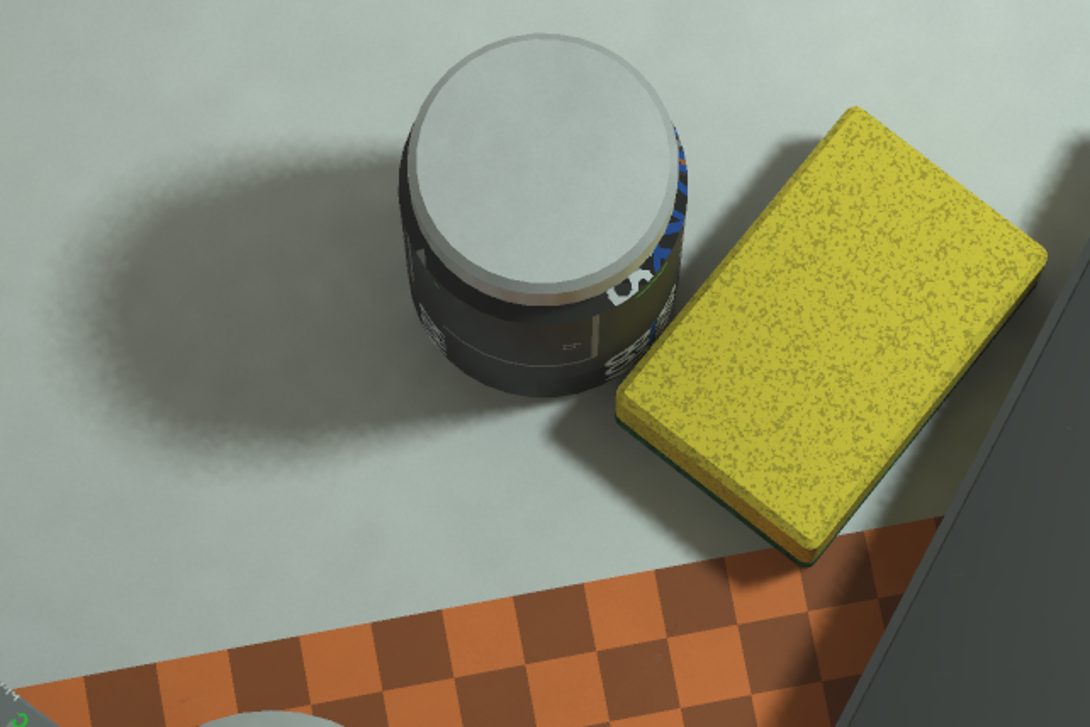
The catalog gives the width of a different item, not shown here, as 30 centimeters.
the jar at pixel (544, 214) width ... 6.3 centimeters
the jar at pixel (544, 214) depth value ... 99.9 centimeters
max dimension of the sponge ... 9.4 centimeters
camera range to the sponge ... 106.9 centimeters
